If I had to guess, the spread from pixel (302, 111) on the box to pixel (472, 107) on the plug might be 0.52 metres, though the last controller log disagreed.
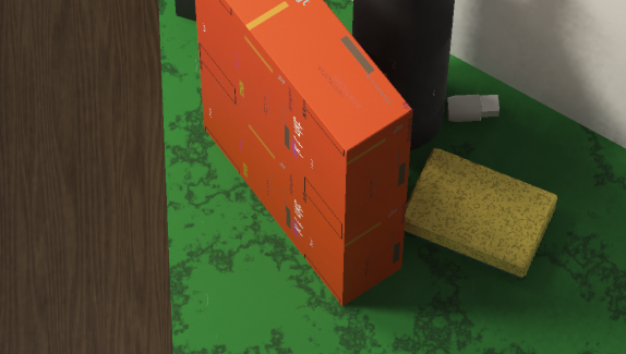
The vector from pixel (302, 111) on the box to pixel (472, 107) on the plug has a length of 0.29 metres.
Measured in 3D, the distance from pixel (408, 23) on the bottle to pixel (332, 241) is 0.18 metres.
